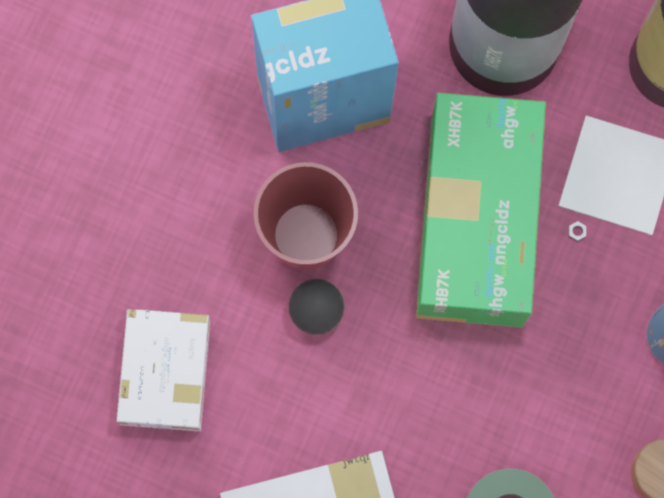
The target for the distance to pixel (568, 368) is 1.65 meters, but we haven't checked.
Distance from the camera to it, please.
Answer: 1.56 meters
